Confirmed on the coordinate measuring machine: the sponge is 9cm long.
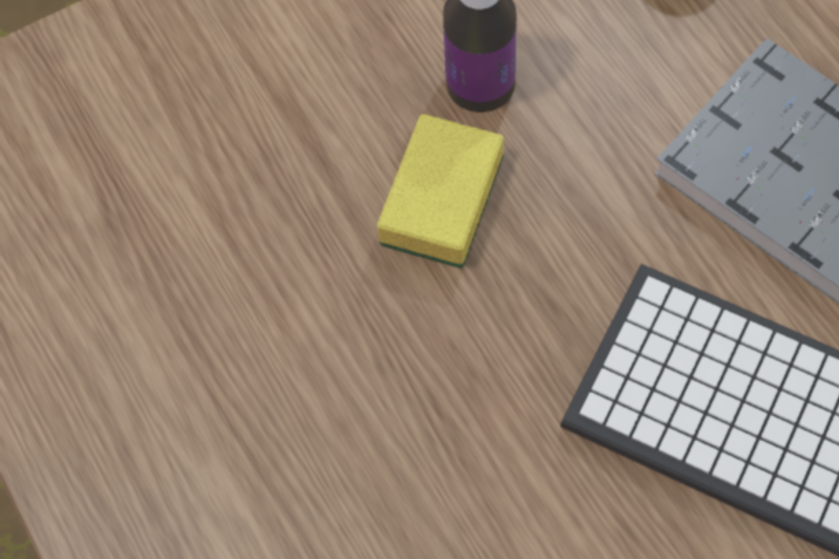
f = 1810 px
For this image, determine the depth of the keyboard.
The depth is 106.1cm.
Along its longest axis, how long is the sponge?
That's given as 9cm.
